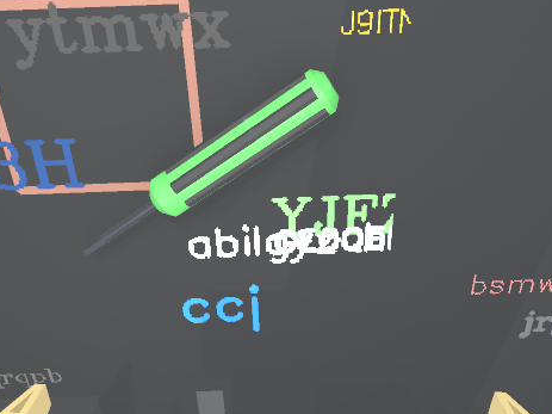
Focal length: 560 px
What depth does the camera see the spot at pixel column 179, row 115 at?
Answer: 186 mm
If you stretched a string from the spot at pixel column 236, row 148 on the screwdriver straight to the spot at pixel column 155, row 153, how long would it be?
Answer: 34 mm
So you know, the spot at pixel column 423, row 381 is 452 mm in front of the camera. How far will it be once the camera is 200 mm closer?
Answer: 252 mm
